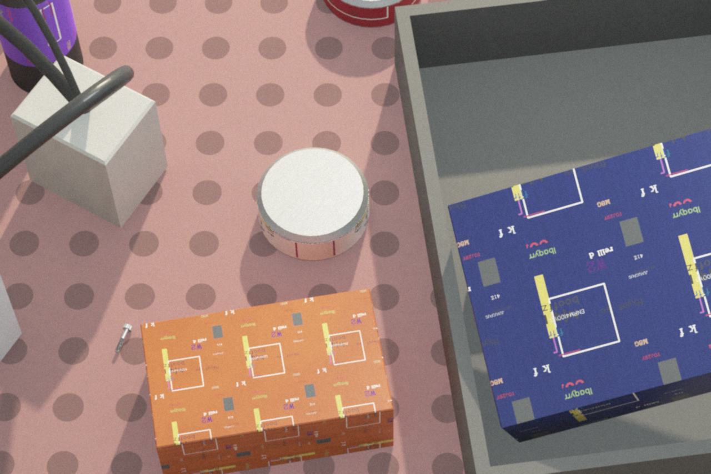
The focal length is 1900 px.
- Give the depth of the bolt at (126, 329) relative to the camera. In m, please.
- 1.41 metres.
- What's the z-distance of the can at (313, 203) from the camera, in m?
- 1.43 metres.
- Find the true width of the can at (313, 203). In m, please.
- 0.08 metres.
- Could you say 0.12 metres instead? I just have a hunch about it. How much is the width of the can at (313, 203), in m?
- 0.08 metres.
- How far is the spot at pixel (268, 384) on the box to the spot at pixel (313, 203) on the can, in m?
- 0.17 metres.
